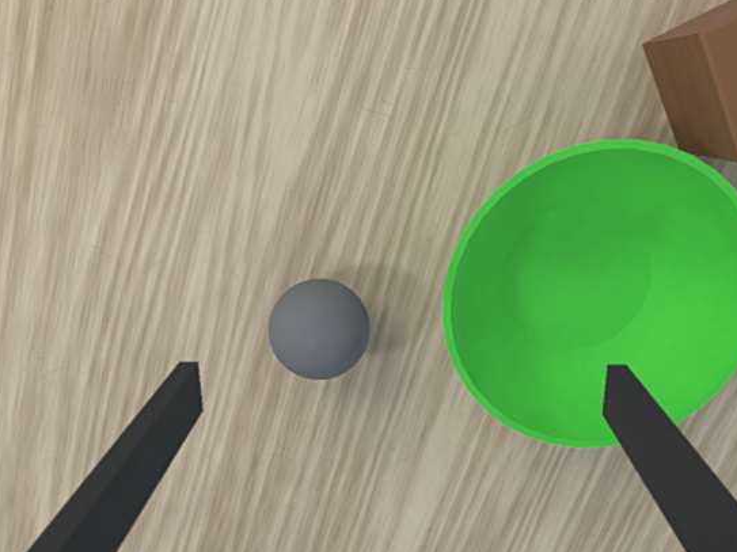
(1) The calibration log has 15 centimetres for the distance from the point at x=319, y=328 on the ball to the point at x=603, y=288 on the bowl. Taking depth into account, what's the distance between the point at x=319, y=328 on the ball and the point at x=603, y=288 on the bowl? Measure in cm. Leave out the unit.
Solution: 15
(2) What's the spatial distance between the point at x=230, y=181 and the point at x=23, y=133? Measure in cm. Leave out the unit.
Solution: 10
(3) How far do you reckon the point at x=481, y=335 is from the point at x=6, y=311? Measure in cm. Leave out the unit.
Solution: 24.7
